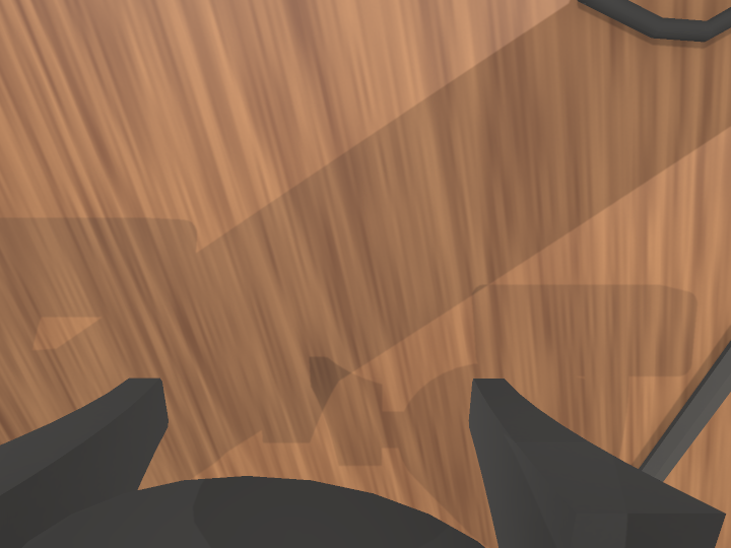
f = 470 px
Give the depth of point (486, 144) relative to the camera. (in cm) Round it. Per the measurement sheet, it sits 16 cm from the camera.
16 cm
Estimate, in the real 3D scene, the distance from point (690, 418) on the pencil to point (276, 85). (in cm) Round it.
~20 cm
